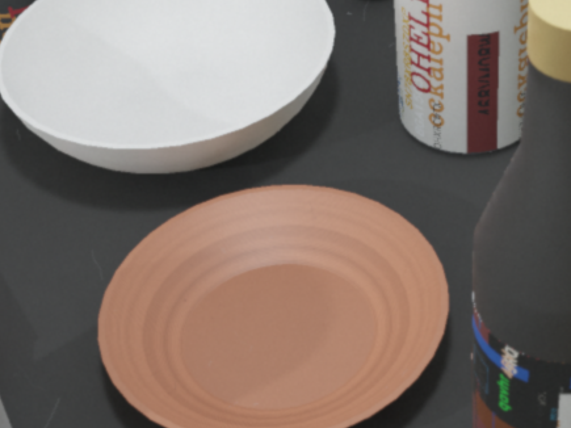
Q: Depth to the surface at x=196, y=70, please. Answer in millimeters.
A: Roughly 701mm.
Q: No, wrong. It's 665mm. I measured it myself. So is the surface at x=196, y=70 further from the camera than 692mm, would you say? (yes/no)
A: No.
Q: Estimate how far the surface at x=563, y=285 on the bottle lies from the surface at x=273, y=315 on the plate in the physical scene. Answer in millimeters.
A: Roughly 206mm.
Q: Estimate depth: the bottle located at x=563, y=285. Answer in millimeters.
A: Roughly 344mm.
